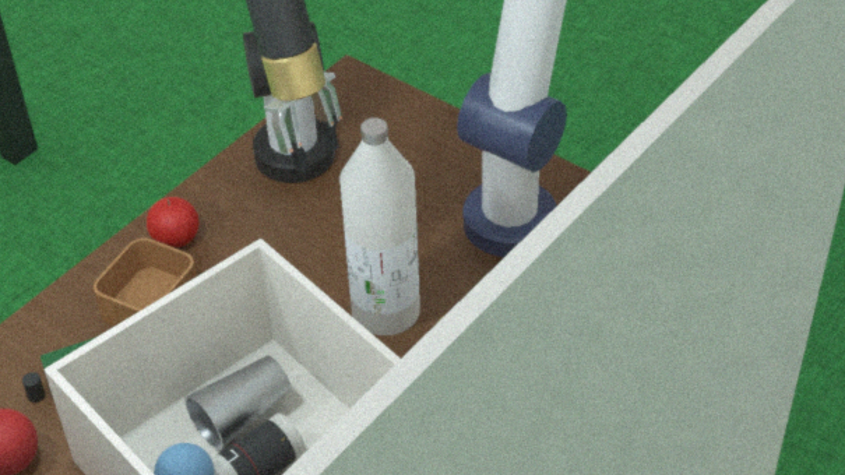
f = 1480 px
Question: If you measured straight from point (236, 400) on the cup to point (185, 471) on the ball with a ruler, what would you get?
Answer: 0.14 metres

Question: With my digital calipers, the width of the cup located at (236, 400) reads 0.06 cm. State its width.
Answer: It looks closer to 0.06 metres, so I'd double-check that 0.06 cm.

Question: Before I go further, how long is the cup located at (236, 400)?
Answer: 0.13 metres

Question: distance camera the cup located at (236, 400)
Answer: 1.73 metres

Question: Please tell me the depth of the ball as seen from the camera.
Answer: 1.61 metres

